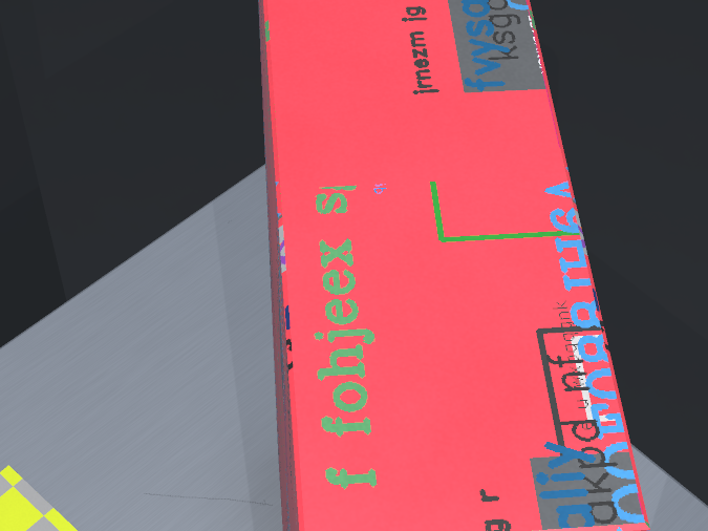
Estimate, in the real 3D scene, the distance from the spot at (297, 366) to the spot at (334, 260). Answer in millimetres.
approx. 23 mm
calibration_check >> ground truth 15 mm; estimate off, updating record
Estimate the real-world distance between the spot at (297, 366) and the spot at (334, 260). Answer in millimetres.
15 mm
